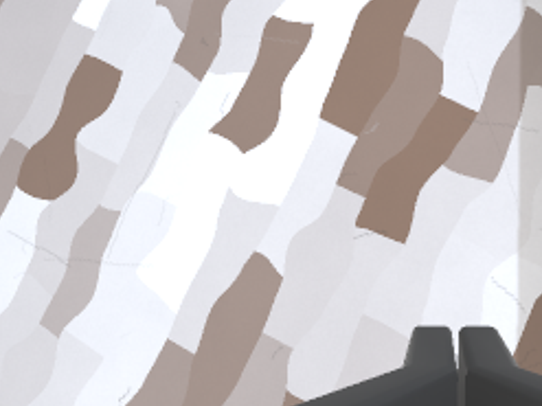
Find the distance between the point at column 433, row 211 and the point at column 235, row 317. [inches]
2.1
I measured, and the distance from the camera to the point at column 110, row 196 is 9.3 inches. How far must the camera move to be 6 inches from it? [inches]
3.3
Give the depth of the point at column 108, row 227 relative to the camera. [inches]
9.2
